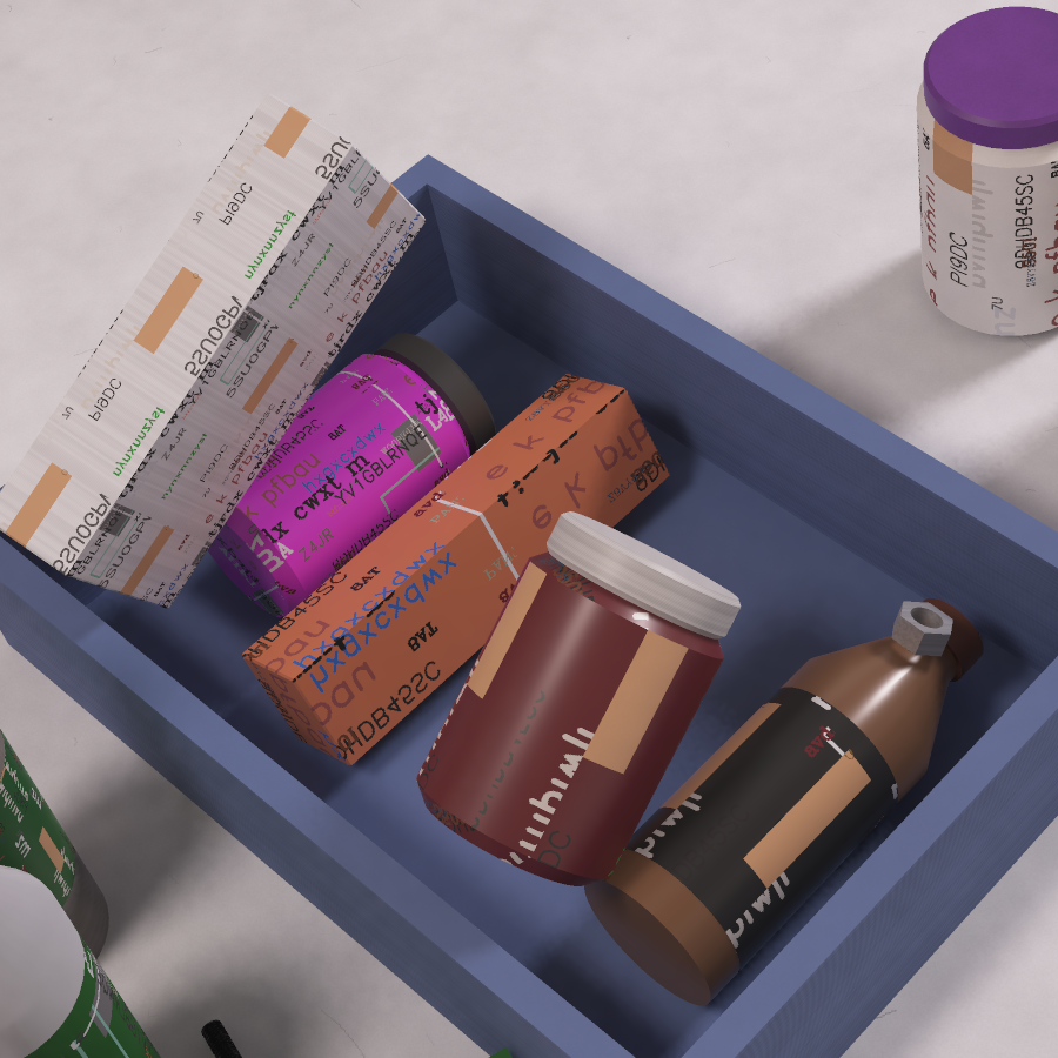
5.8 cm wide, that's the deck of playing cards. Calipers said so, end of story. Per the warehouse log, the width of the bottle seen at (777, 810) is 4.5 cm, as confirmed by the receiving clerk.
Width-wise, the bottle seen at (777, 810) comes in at 4.5 cm.
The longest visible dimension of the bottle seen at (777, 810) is 13.4 cm.
